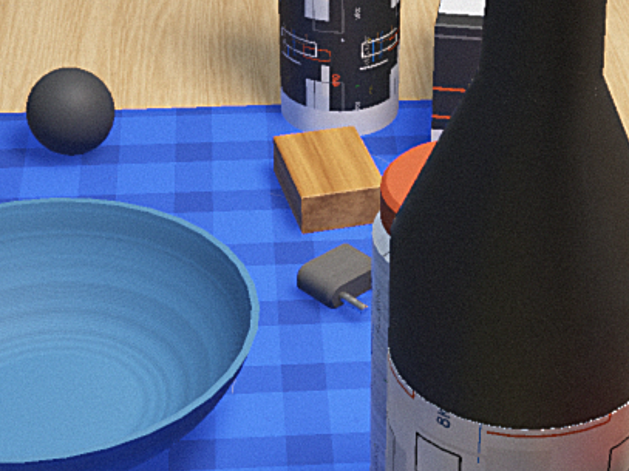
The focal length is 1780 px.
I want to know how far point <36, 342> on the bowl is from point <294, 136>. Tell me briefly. Straight-line distance, point <36, 342> on the bowl to point <294, 136>: 6.9 inches.
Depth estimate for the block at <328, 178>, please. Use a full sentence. Along the camera's viewing axis, the block at <328, 178> is 32.4 inches out.
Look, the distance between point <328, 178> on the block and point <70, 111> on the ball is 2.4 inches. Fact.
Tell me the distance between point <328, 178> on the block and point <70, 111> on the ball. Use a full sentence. Taking depth into account, point <328, 178> on the block and point <70, 111> on the ball are 2.4 inches apart.
